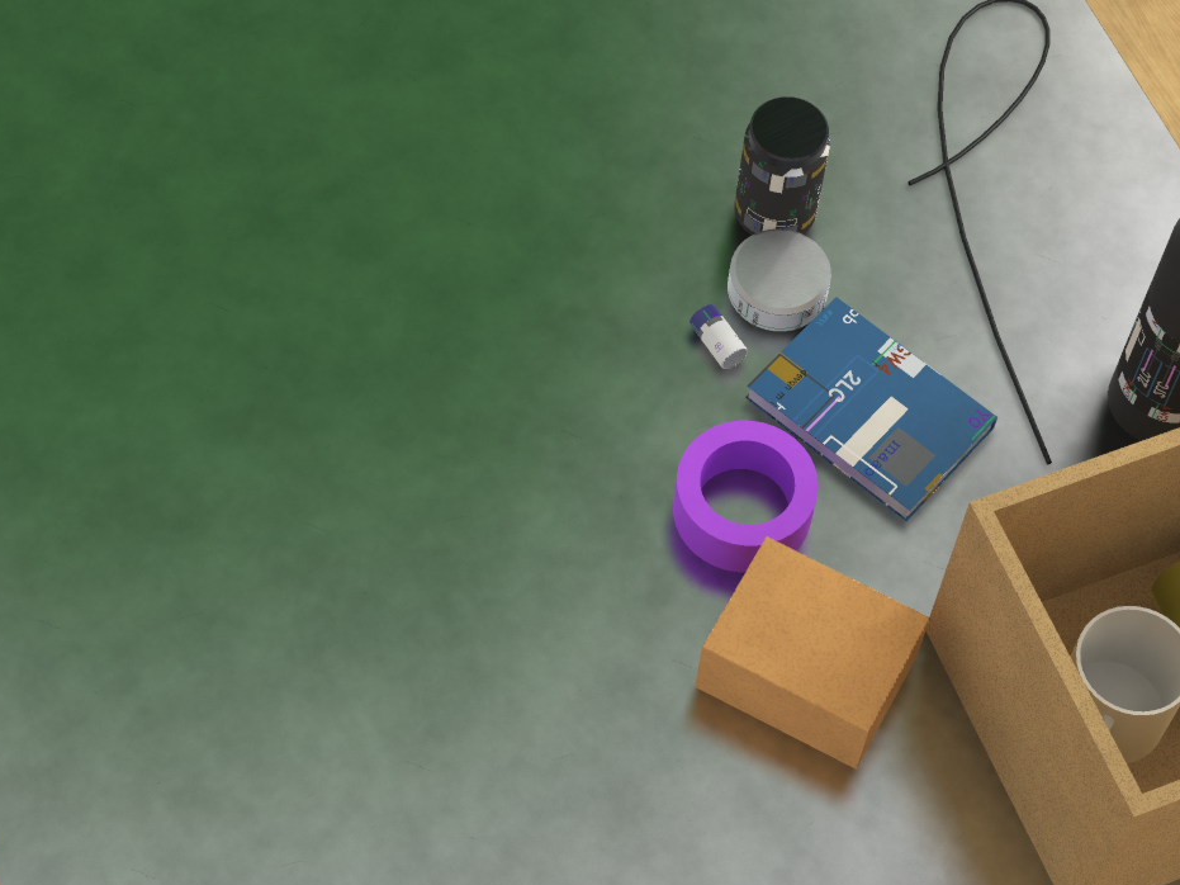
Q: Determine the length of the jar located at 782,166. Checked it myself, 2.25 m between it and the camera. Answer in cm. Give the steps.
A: Depth ≈ 225.0 cm, as given
Edge pixels: (774, 228), (793, 96)
Apparent size = √((793 − 774)² + (228 − 96)²) = 133 px
Focal length ≈ 2700 px
Physical size = depth × apparent size ÷ focal length = 225.0 × 133 ÷ 2700 = 11.1 cm
